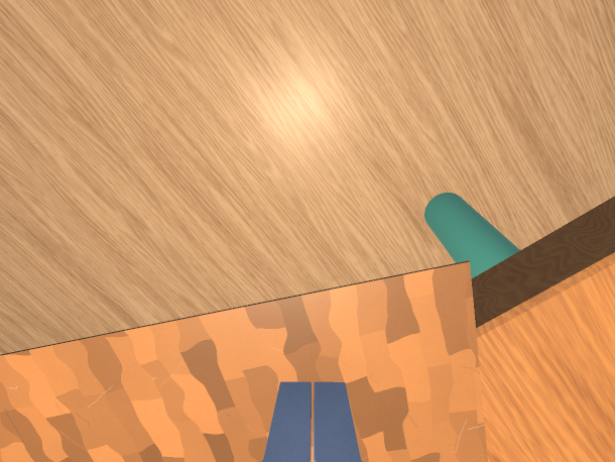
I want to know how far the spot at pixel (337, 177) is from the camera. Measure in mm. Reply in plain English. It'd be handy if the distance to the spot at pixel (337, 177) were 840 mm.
Measured from the camera, the spot at pixel (337, 177) is 852 mm away.
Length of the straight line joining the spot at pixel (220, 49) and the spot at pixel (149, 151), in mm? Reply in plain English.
A straight line from the spot at pixel (220, 49) to the spot at pixel (149, 151) would be 249 mm long.
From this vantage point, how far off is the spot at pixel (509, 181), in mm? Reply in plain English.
Seen from the camera, the spot at pixel (509, 181) lies at a depth of 851 mm.
